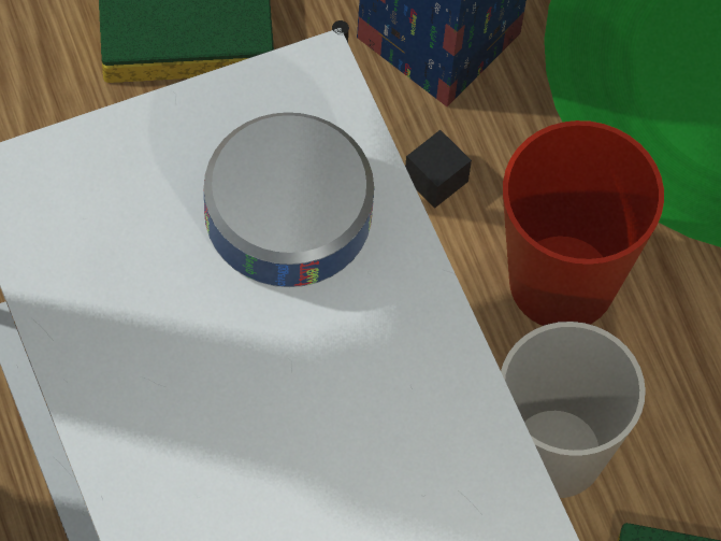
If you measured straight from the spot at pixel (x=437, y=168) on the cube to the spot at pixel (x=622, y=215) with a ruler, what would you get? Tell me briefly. I'd say 0.11 m.
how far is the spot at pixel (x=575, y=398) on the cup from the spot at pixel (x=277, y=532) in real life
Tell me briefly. roughly 0.28 m
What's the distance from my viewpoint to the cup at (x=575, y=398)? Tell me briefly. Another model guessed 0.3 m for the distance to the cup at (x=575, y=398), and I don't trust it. 1.61 m from the camera.
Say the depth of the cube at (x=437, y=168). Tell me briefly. I'd say 1.67 m.
